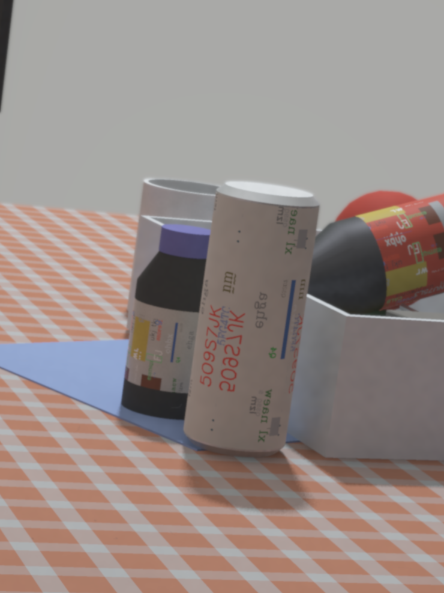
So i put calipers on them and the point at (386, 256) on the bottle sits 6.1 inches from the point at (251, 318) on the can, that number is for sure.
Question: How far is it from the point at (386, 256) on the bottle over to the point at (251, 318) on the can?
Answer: 6.1 inches

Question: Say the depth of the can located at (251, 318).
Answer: ~34.1 inches

